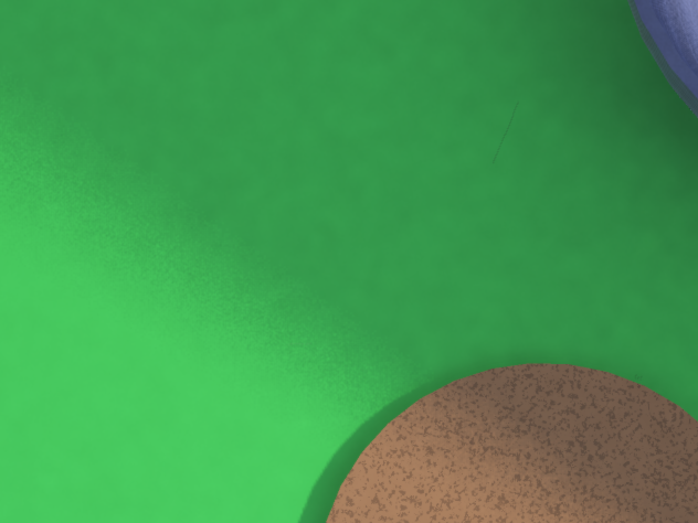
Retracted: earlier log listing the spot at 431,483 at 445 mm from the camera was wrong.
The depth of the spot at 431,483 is 400 mm.
